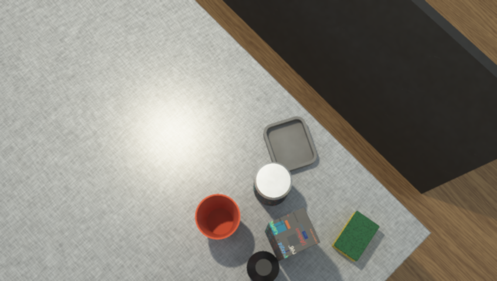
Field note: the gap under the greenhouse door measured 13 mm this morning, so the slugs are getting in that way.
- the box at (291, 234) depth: 1002 mm
